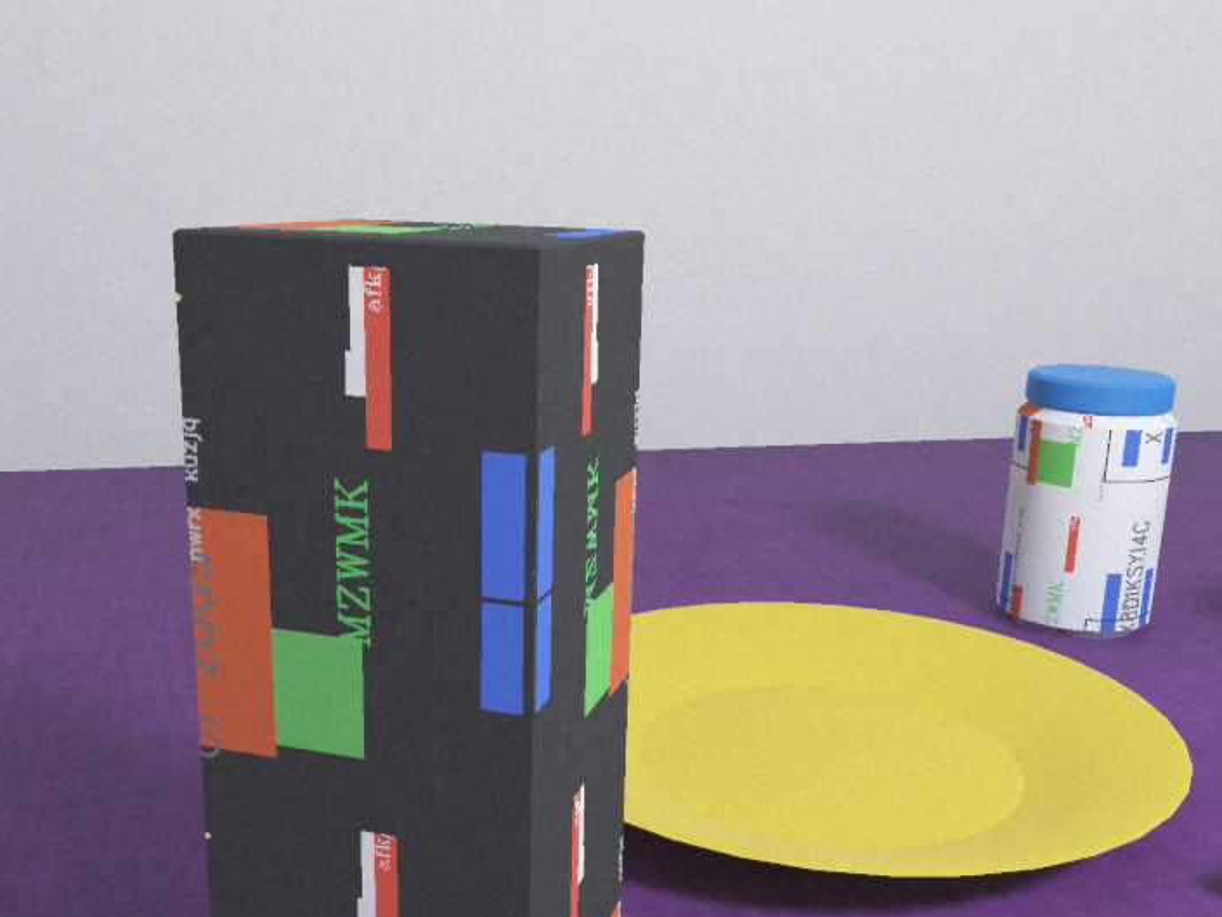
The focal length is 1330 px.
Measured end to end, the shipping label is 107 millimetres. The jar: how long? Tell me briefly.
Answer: The overall length of the jar works out to 125 millimetres.
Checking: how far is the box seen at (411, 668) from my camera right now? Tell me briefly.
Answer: The distance between the lens and the box seen at (411, 668) is 256 millimetres.
